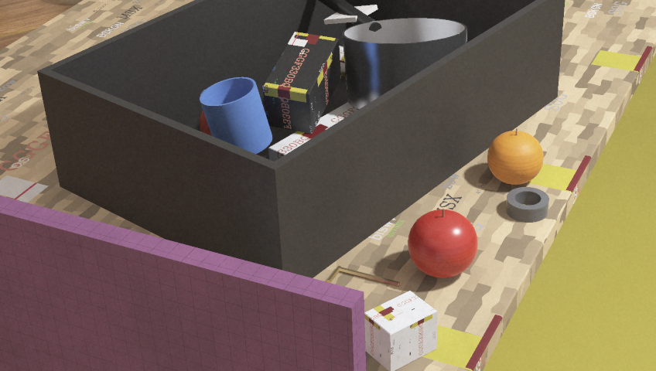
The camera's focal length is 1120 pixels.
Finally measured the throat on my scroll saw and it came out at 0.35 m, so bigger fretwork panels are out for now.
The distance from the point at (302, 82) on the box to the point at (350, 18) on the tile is 0.21 m.
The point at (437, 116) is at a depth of 1.39 m.
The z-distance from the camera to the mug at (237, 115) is 1.39 m.
